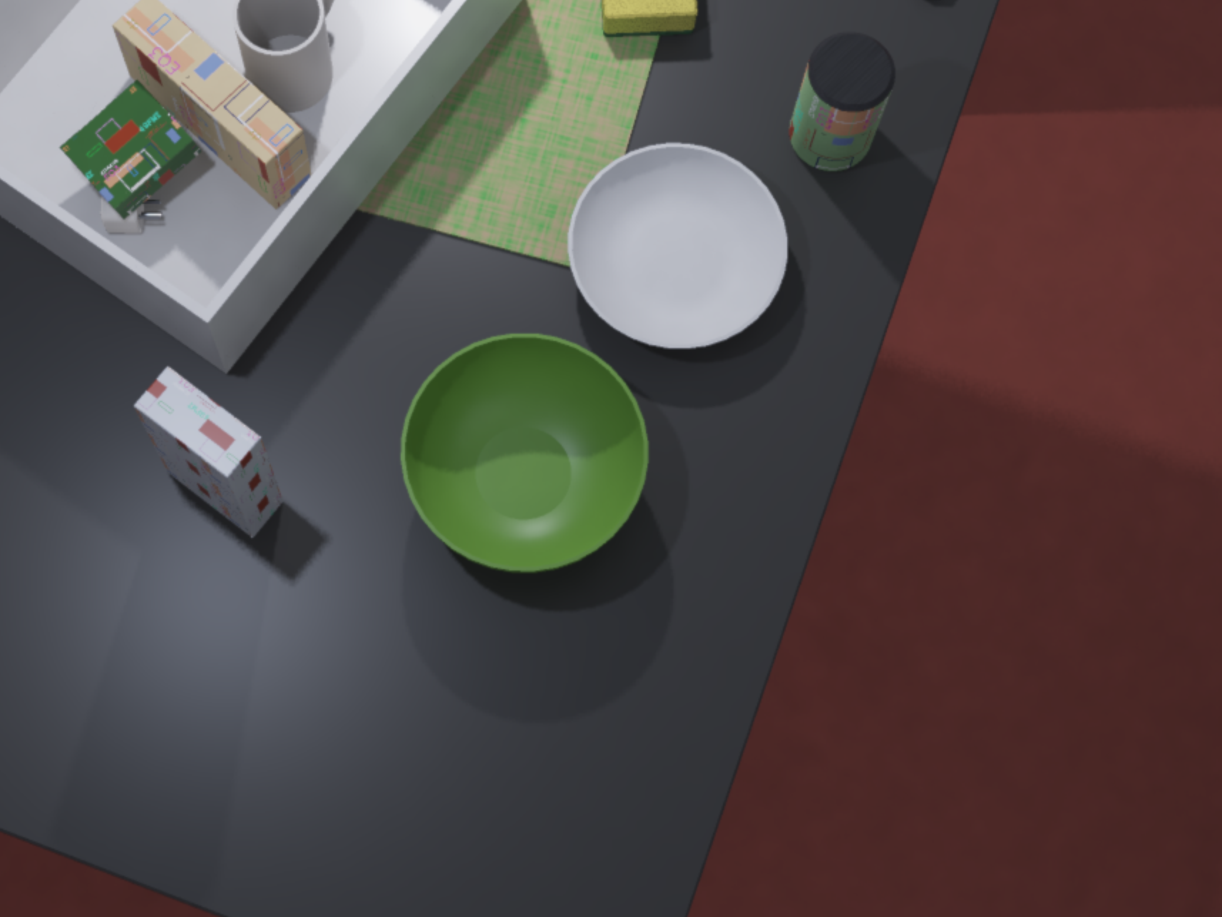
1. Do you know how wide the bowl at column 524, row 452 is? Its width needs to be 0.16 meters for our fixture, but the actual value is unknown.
around 0.18 meters
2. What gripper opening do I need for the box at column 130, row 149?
around 0.08 meters
